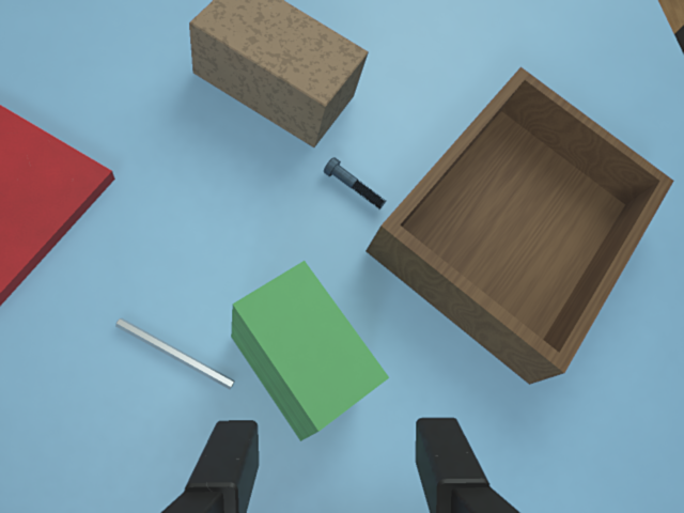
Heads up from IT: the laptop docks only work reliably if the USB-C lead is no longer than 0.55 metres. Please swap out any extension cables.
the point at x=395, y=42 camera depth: 0.412 metres.
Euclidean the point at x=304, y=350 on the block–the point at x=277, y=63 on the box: 0.178 metres.
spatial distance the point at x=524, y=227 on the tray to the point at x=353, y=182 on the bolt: 0.121 metres.
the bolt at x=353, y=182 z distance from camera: 0.346 metres.
